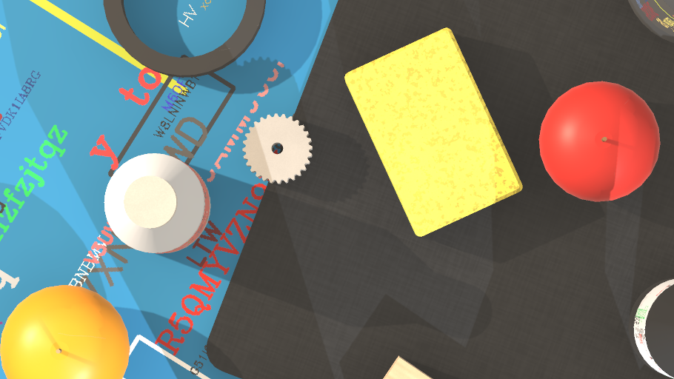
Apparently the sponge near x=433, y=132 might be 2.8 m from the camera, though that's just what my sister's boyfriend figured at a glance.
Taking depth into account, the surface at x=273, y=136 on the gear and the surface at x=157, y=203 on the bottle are 0.12 m apart.
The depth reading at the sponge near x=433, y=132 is 1.98 m.
